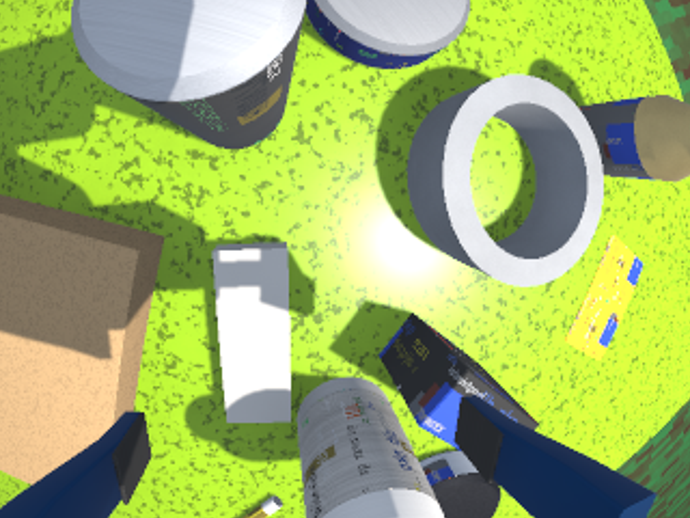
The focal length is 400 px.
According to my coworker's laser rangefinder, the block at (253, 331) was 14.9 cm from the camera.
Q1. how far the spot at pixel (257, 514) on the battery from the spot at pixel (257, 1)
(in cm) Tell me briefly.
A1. 22 cm

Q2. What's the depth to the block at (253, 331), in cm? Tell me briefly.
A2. 14.9 cm.

